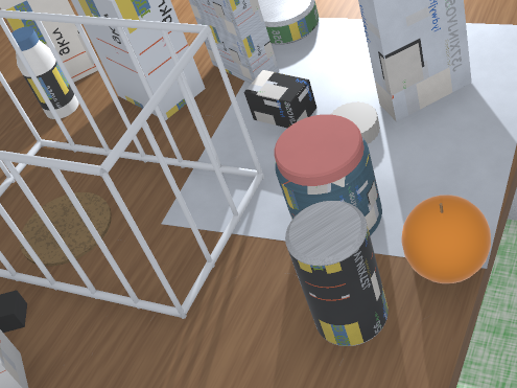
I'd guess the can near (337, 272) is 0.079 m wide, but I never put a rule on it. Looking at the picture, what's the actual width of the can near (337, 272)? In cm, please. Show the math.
Distance from the camera ~ 65.6 cm
Endpoints: (301, 286), (375, 261)
Span in pixels = sqrt((375 - 301)**2 + (286 - 261)**2) = 78 px
Focal length ~ 820 px
True span = distance from the camera * span in pixels / focal length = 65.6 * 78 / 820 = 6.2 cm
